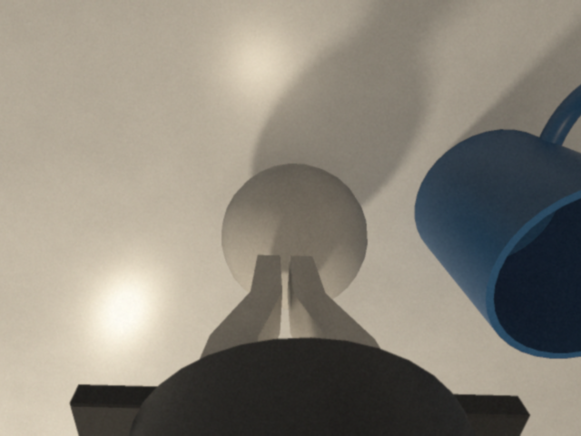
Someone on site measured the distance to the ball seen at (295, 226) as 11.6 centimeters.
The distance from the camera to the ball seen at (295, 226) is 11.6 centimeters.
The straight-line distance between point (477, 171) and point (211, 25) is 9.7 centimeters.
